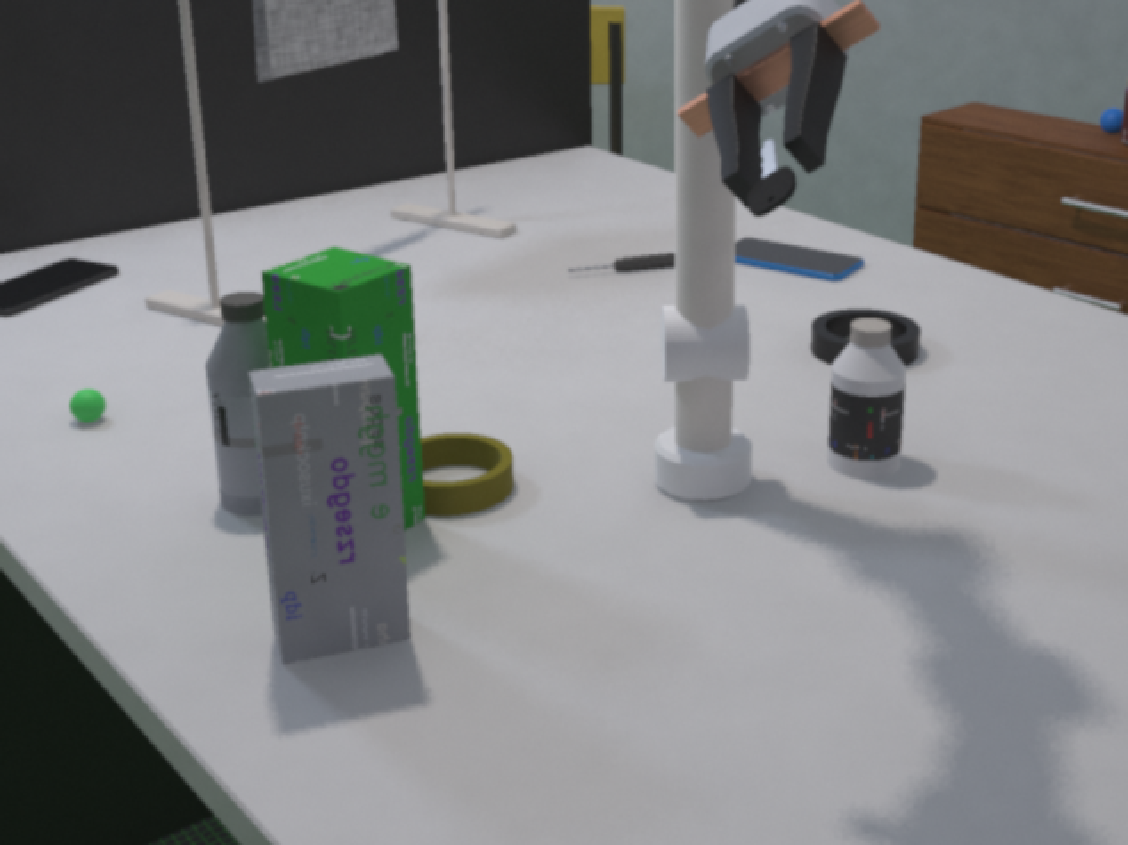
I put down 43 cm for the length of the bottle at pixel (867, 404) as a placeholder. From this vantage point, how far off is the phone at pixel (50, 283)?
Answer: 155.1 cm
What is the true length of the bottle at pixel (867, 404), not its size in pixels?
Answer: 12.2 cm
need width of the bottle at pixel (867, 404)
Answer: 5.4 cm
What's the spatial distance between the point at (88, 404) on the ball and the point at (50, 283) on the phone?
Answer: 36.7 cm
